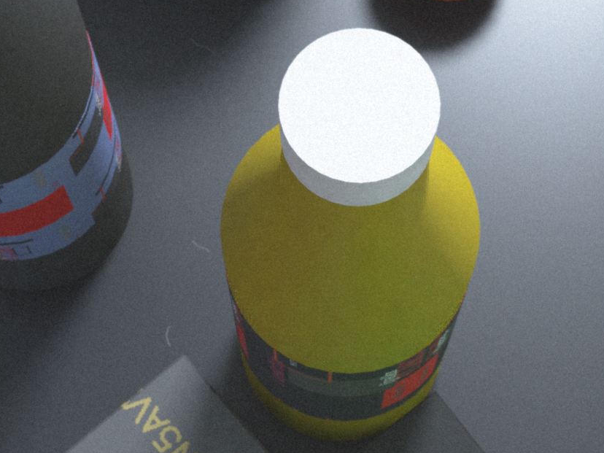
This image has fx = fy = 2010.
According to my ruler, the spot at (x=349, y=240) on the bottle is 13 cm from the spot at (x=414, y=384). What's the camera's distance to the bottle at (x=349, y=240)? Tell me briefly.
42.2 cm.
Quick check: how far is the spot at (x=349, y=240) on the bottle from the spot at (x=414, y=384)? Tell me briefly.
13 cm, as you mentioned.
